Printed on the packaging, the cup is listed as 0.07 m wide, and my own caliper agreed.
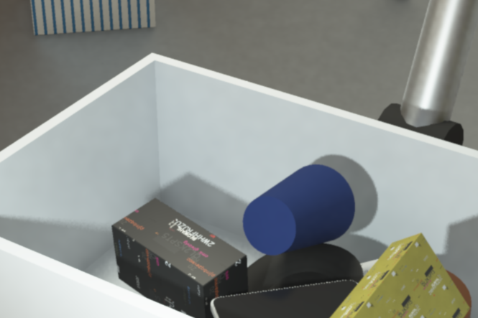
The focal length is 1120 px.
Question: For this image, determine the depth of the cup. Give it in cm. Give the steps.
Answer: True size = 7.0 cm, as given
Edges: (289, 176), (307, 246)
Size in pixels = √((307 − 289)² + (246 − 176)²) = 72 px
Depth = focal length × true size ÷ size in pixels = 1120 × 7.0 ÷ 72 = 108.9 cm
